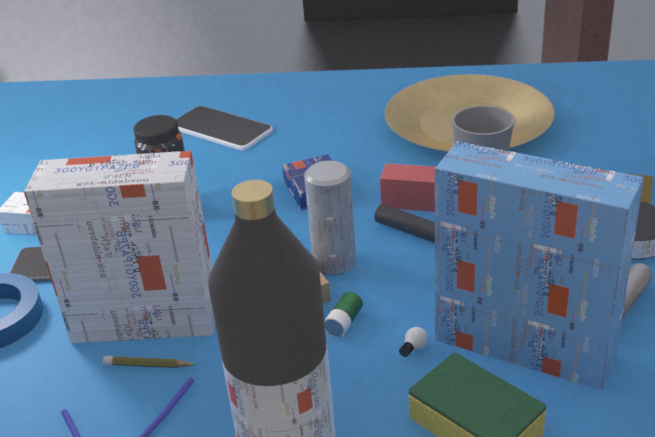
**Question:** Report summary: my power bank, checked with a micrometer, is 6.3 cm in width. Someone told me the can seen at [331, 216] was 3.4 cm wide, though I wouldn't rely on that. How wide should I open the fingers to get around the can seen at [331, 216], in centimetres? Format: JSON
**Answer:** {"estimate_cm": 5.2}

